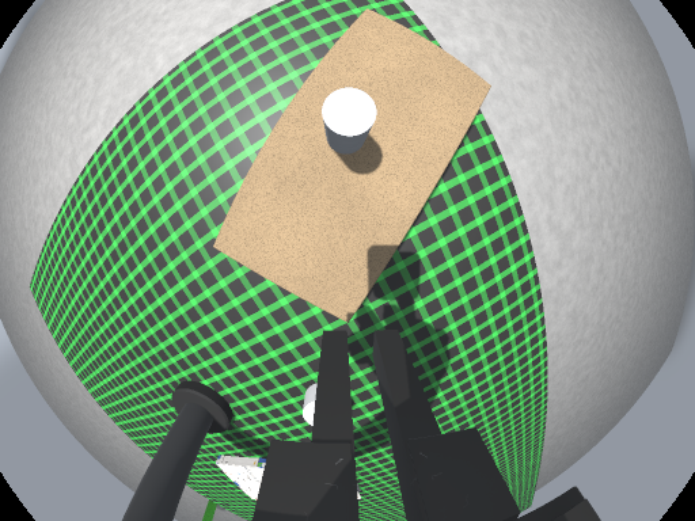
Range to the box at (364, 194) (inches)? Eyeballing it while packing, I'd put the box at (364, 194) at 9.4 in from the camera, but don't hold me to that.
6.7
